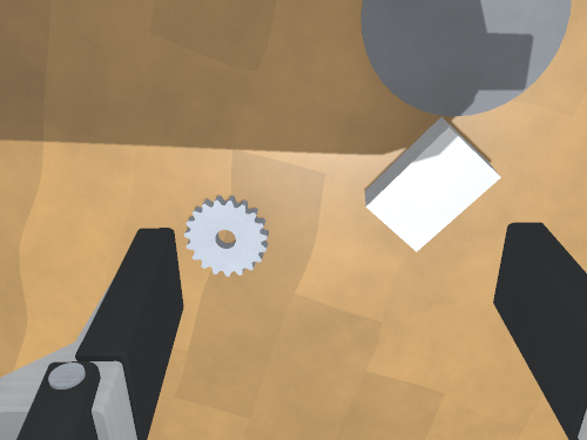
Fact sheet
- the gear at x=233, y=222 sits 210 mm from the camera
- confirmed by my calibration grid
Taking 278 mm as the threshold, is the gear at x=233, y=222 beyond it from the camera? no
